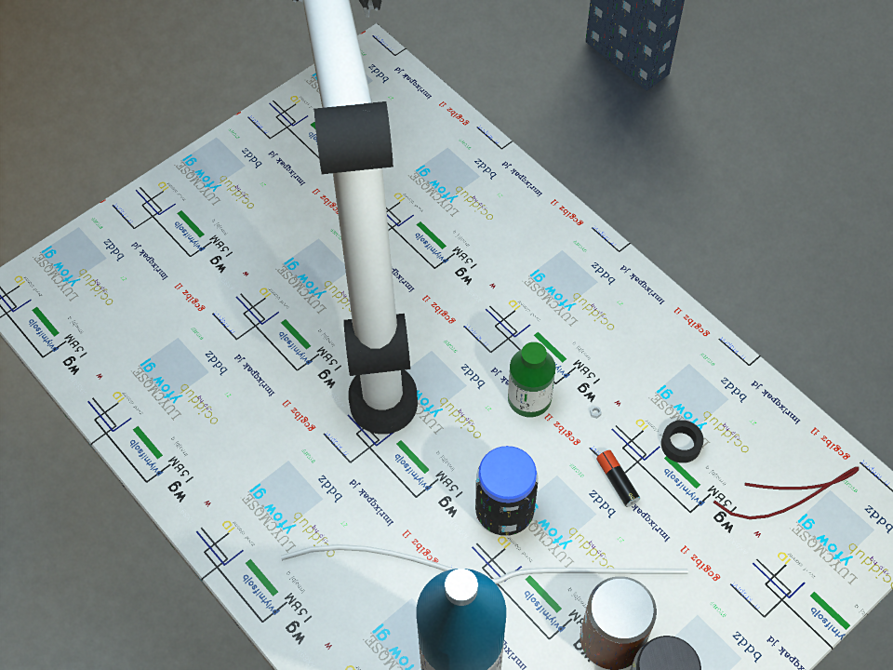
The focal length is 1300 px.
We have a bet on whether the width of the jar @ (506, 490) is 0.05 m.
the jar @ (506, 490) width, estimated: 0.07 m
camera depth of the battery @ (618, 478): 1.56 m
